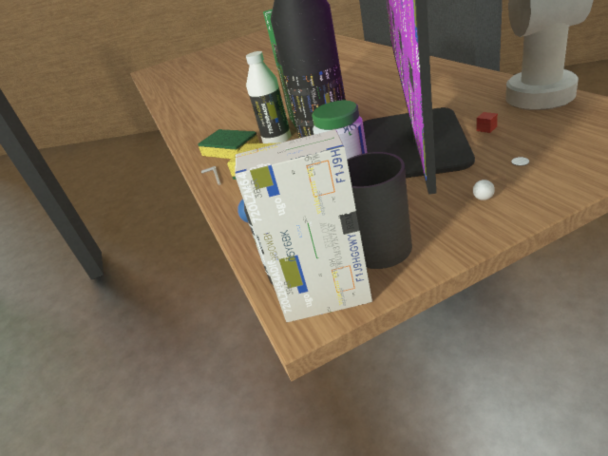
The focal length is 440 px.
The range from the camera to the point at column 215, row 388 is 155.1 centimetres.
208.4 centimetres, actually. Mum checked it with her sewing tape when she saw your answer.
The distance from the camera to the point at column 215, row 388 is 208.4 centimetres.
